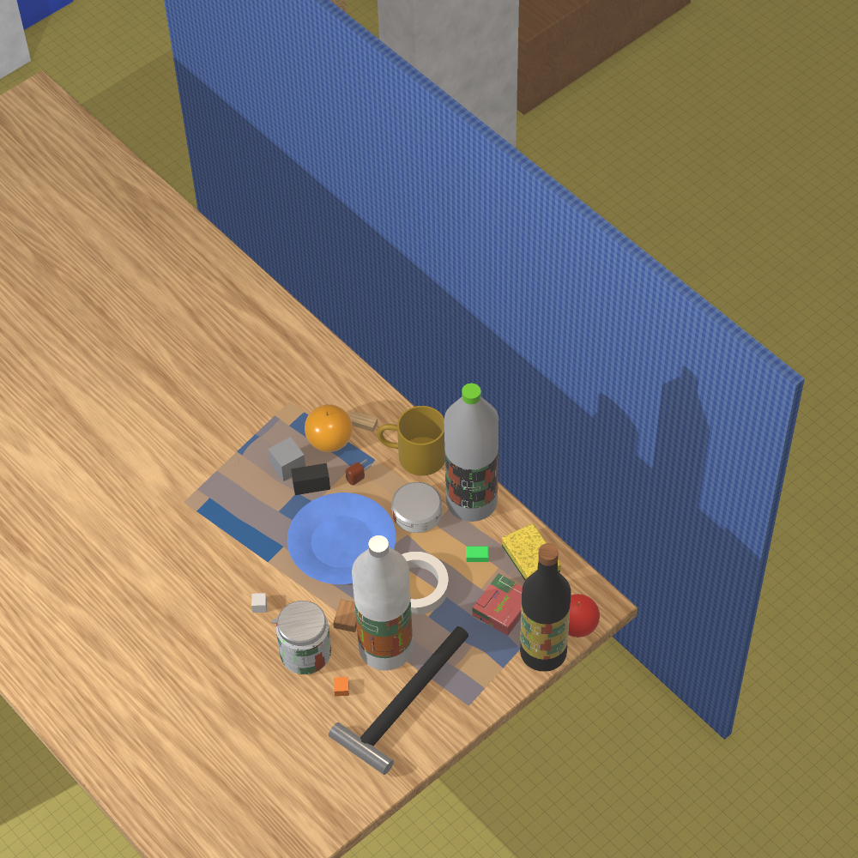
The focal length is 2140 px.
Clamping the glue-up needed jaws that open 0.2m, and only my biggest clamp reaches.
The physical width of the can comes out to 0.08m.
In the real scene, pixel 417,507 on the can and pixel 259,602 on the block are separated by 0.31m, point to point.
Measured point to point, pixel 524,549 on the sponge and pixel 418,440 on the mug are 0.3m apart.
